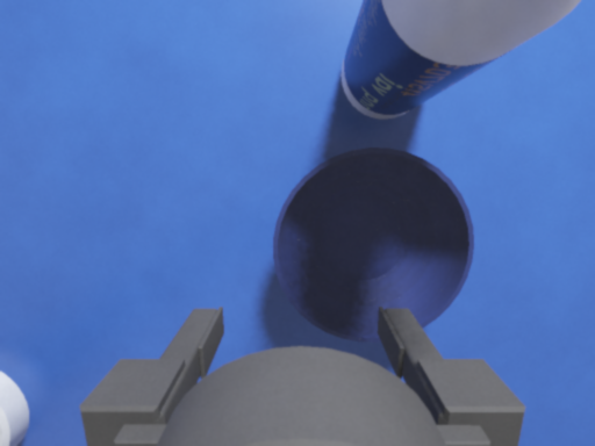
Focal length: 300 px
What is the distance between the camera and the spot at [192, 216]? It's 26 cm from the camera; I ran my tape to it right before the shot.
26 cm

